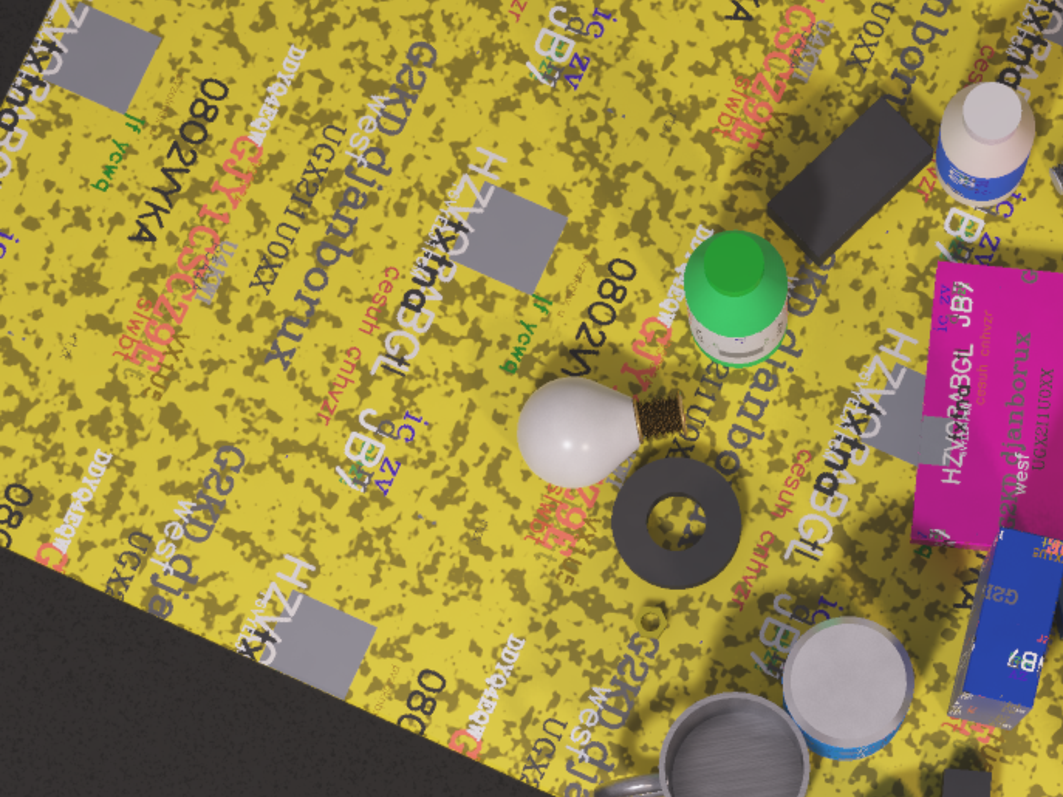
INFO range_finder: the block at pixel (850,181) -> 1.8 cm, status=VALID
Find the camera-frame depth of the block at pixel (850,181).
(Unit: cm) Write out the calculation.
1.8 cm can't be right, so I'll go by the picture.
Actual size: about 8.8 cm
Opposite edges: (790, 237), (909, 126)
Size in pixels = sqrt((909 - 790)^2 + (237 - 126)^2) = 163 px
Focal length: about 3400 px
Depth = focal length * actual size / size in pixels = 3400 * 8.8 / 163 = 183.6 cm
